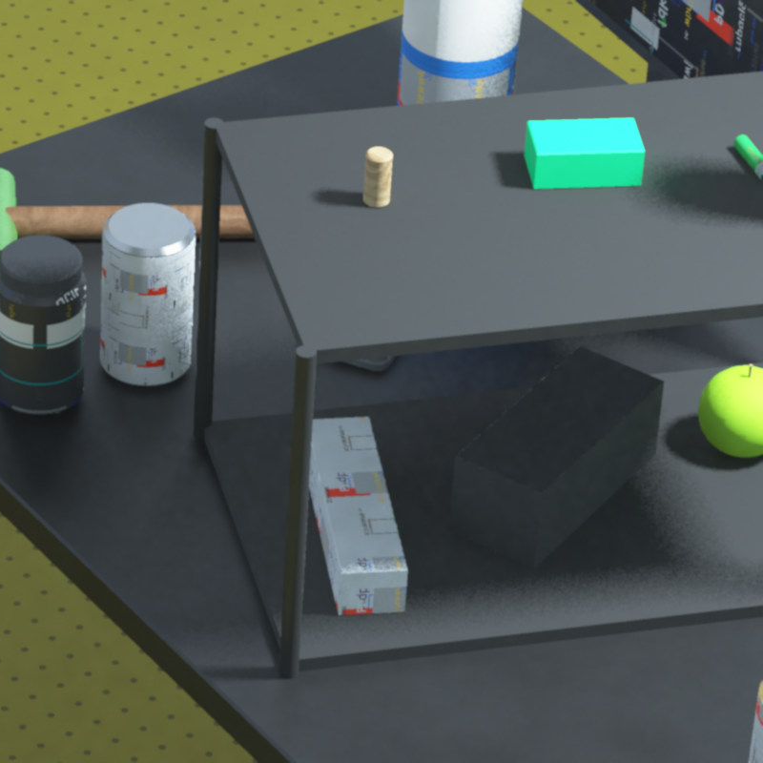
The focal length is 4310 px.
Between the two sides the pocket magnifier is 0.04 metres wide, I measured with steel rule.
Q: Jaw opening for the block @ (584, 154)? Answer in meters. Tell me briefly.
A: Maybe 0.05 metres.
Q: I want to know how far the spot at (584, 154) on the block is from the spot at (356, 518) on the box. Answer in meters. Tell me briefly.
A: Close to 0.29 metres.
